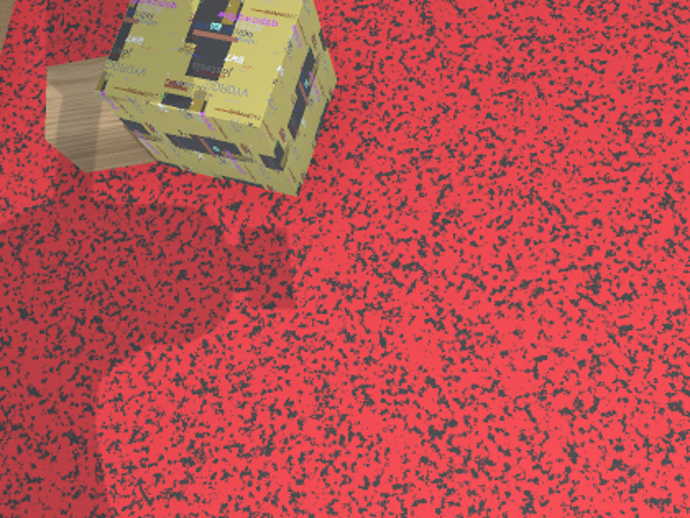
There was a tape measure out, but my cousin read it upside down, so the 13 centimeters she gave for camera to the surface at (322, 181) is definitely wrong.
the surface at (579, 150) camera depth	42.2 centimeters
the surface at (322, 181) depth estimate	43.9 centimeters
